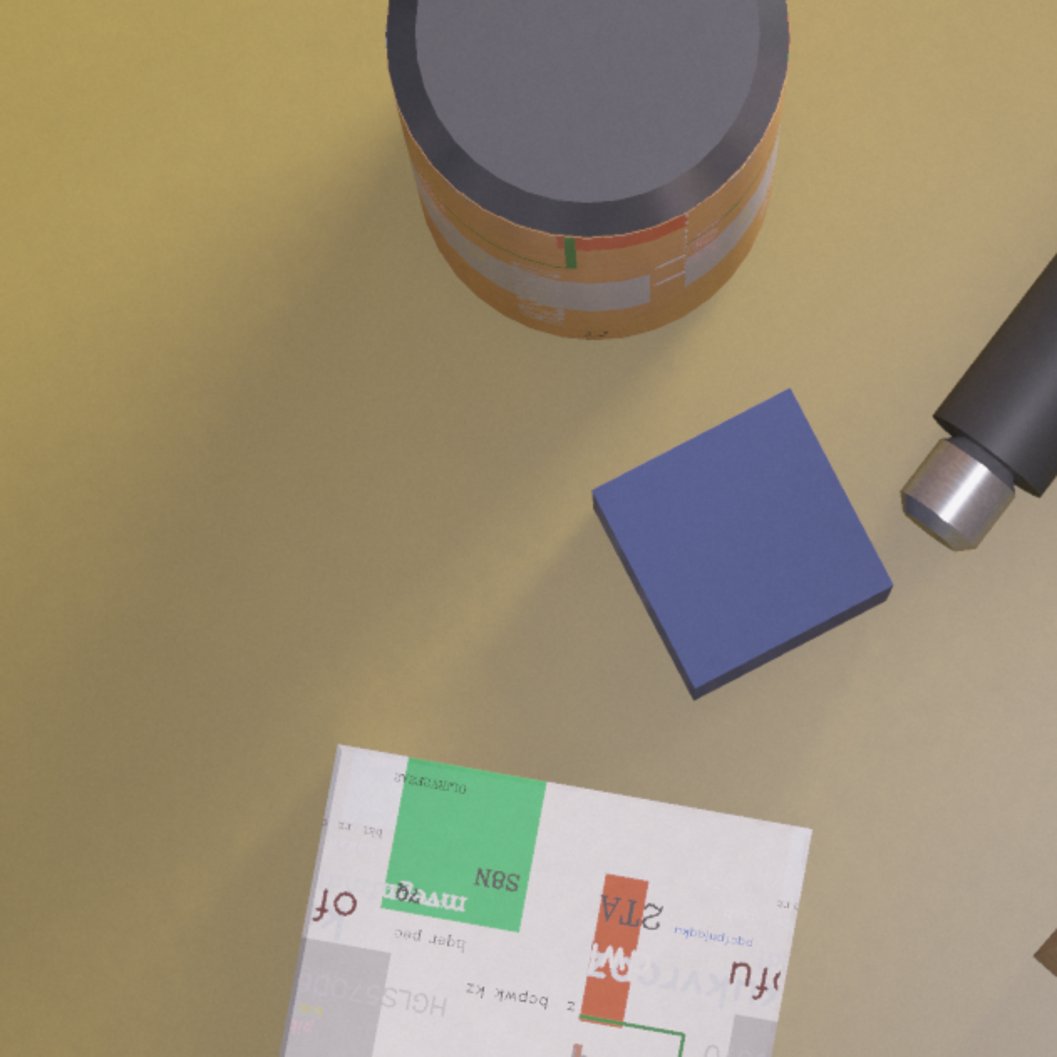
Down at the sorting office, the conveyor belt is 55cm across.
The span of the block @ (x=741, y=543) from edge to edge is 3cm.
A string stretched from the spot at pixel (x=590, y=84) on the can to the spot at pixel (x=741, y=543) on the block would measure 12cm.
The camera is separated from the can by 93cm.
